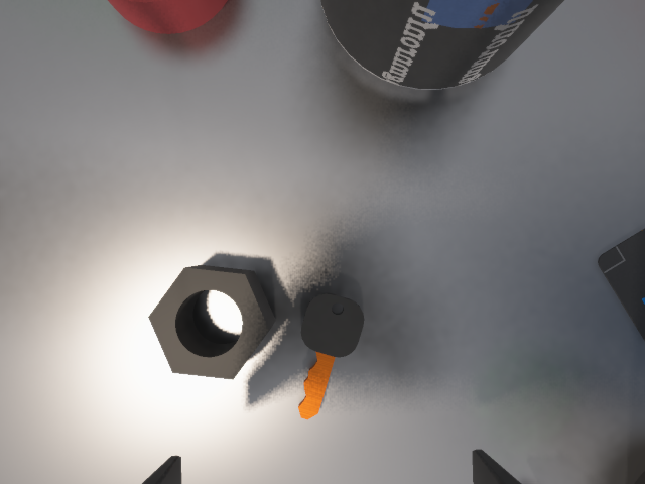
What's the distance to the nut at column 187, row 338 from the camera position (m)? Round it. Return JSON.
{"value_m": 0.13}

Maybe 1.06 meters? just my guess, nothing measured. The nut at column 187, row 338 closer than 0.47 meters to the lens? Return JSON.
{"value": true}

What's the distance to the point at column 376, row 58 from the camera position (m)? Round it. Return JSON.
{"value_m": 0.13}

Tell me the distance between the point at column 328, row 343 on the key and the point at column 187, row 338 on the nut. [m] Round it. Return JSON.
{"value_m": 0.05}

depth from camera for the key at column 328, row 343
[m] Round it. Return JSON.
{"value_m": 0.14}

